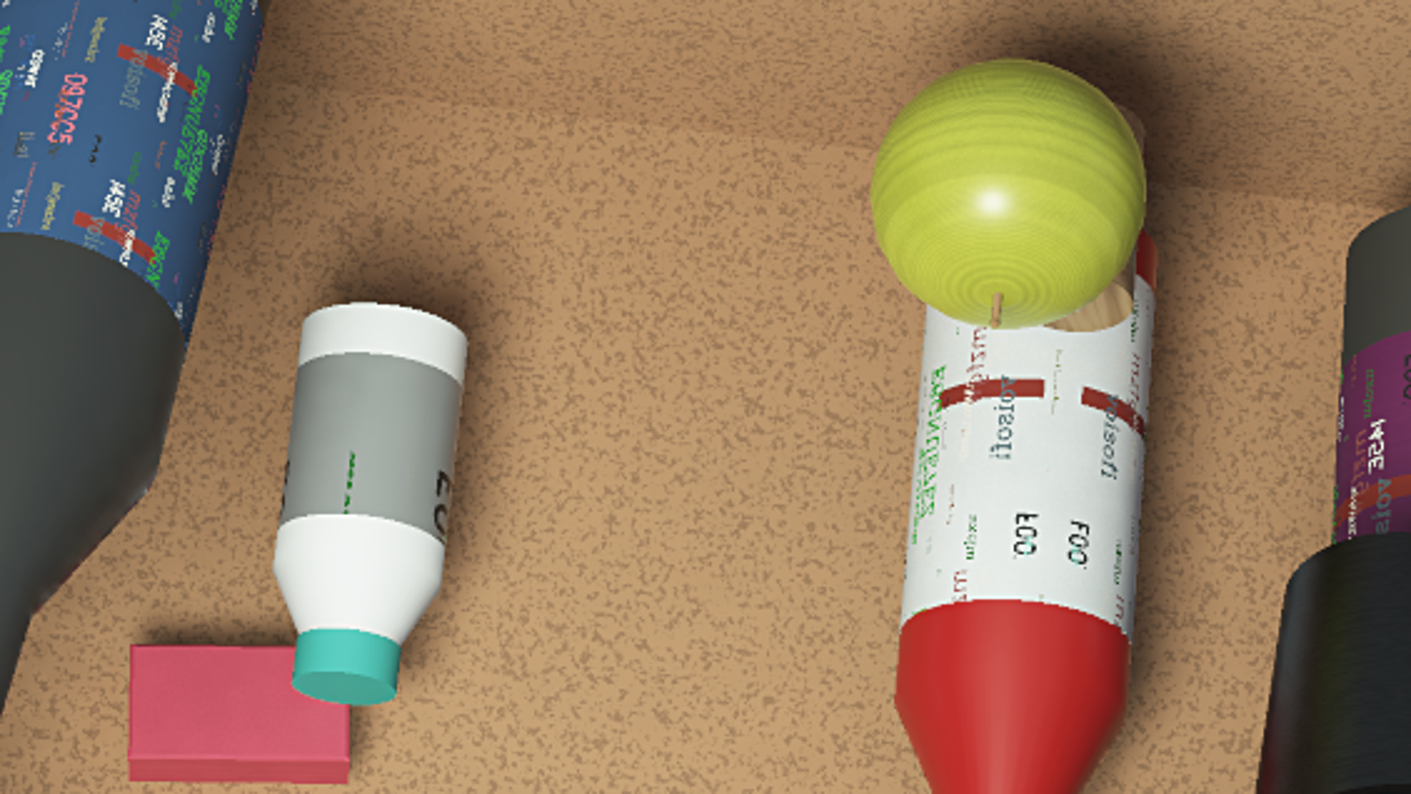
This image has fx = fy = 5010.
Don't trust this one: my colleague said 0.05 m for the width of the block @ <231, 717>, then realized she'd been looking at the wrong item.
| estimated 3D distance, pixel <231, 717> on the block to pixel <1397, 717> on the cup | 0.33 m |
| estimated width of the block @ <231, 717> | 0.04 m |
